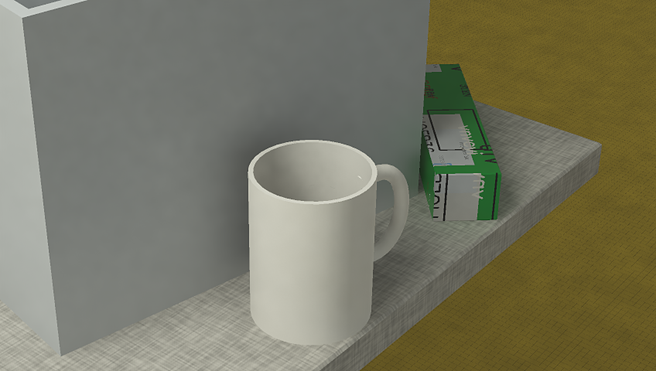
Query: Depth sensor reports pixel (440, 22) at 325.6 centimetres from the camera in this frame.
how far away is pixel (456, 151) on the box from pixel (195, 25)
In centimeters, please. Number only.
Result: 28.5
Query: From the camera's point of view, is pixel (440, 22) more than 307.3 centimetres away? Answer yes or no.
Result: Yes.
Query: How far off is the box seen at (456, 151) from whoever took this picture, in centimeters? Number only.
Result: 100.1
